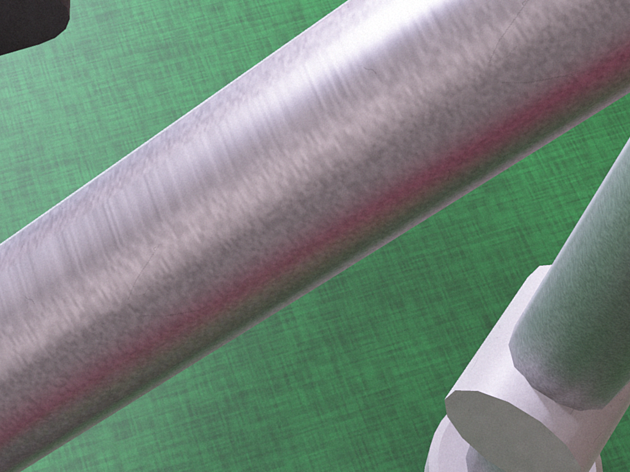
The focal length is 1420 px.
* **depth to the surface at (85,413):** 322 millimeters
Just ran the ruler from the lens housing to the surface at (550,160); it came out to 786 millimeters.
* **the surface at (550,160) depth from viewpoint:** 786 millimeters
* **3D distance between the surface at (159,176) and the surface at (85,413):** 60 millimeters
